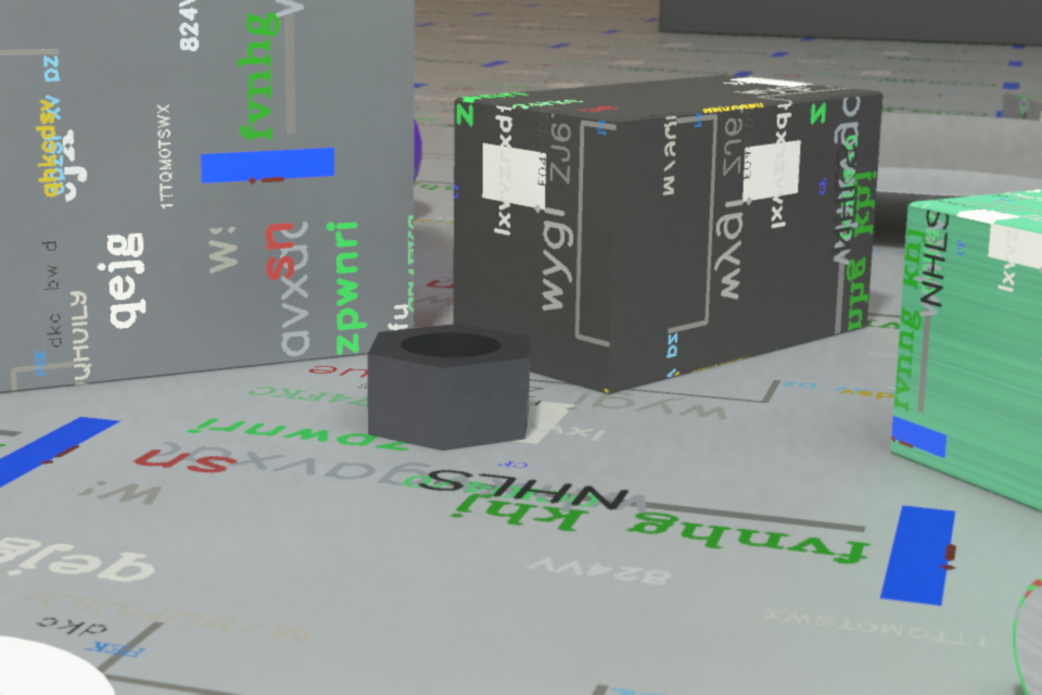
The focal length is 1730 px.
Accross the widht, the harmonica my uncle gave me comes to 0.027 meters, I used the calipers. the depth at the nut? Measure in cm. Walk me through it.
True span ≈ 3.9 cm
Endpoints: (368, 387), (529, 387)
Span in the image = 529 - 368 = 161 px
Distance from the camera = focal length × true span / span in the image = 1730 × 3.9 / 161 = 41.9 cm
